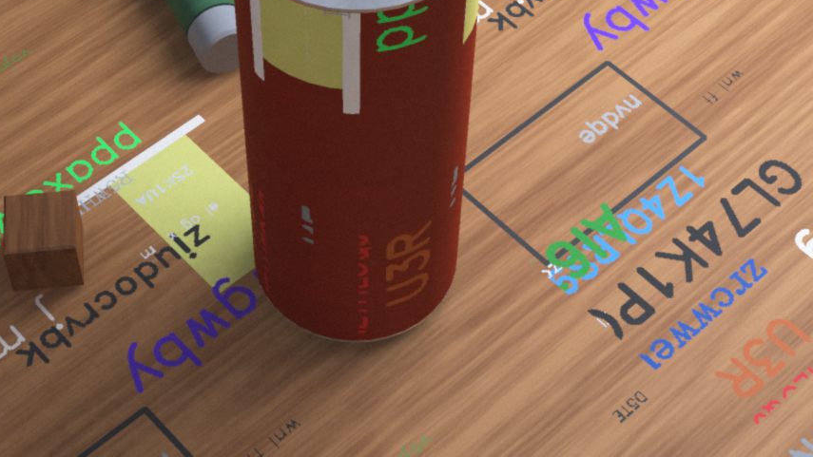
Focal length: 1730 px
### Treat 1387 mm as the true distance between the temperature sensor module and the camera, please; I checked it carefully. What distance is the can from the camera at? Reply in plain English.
About 356 mm.

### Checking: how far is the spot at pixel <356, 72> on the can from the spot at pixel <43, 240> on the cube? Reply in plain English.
124 mm

